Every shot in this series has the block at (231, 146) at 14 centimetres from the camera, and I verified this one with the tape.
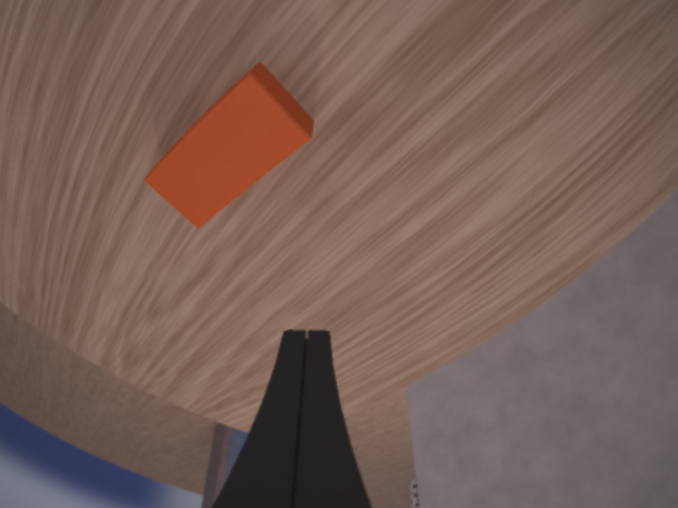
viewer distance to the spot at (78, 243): 20.2 centimetres
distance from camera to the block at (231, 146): 14 centimetres
